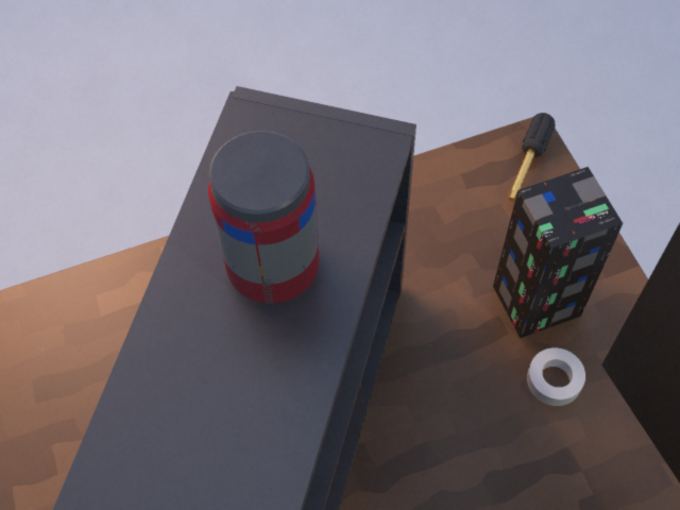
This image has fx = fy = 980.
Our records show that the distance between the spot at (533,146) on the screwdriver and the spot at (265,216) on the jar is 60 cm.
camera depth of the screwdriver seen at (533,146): 117.2 cm
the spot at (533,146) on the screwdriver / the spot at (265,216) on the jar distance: 60 cm
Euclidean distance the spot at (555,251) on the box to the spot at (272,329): 30.5 cm
